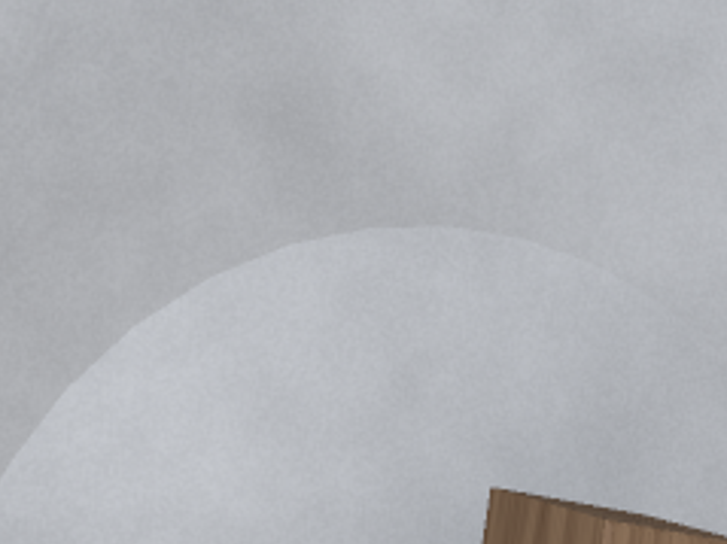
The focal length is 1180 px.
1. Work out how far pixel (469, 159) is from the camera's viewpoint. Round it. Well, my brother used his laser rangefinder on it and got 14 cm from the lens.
14 cm
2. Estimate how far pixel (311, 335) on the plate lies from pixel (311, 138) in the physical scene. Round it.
About 2 cm
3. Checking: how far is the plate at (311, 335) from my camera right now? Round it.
About 13 cm
